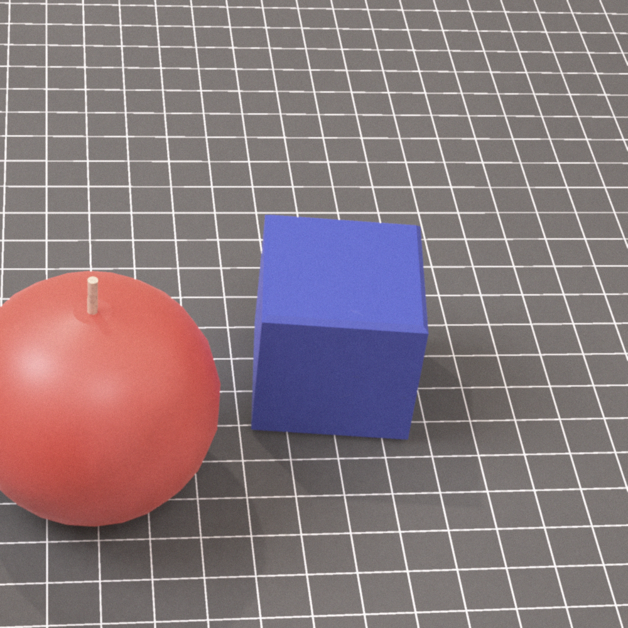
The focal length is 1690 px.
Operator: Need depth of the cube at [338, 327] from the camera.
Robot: About 440 mm
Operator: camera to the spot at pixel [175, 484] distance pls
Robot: About 419 mm
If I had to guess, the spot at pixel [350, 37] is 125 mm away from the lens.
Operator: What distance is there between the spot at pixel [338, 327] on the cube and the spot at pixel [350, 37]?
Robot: About 204 mm
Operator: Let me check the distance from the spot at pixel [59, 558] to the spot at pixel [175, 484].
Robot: About 38 mm
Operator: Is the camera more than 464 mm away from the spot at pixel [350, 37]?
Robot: Yes
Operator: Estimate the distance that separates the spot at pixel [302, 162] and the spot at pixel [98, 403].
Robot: About 182 mm
